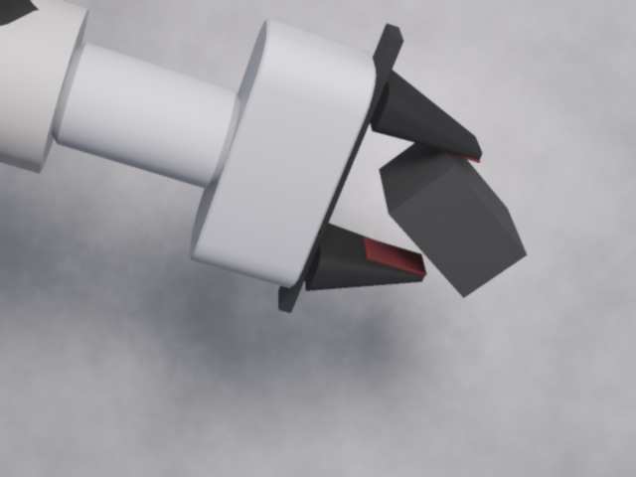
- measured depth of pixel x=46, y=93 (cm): 39.9
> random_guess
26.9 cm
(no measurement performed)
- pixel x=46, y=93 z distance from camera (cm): 39.9
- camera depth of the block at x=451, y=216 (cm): 44.4
